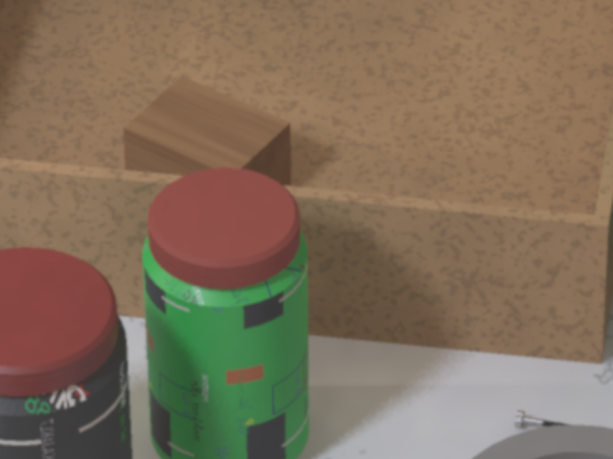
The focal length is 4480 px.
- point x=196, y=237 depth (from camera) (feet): 5.7
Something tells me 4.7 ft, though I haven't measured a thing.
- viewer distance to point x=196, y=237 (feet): 5.7
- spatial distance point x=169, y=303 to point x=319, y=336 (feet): 0.5
